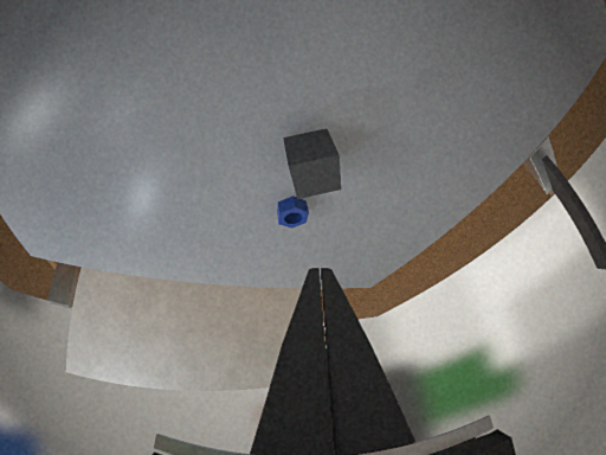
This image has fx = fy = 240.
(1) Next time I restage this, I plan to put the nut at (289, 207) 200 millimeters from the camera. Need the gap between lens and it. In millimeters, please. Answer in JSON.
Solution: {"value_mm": 247}
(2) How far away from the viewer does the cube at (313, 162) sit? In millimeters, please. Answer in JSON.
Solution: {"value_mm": 172}
